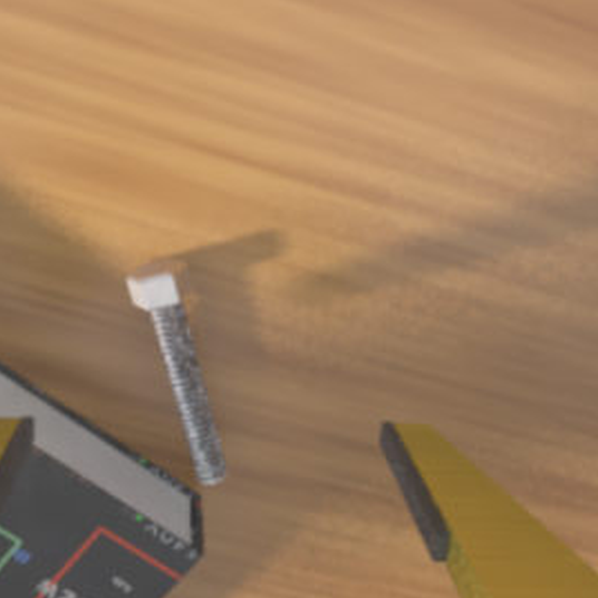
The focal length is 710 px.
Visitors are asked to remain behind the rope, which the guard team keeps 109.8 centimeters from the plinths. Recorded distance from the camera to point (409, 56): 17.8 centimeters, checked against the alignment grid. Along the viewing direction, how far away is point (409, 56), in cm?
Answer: 17.8 cm
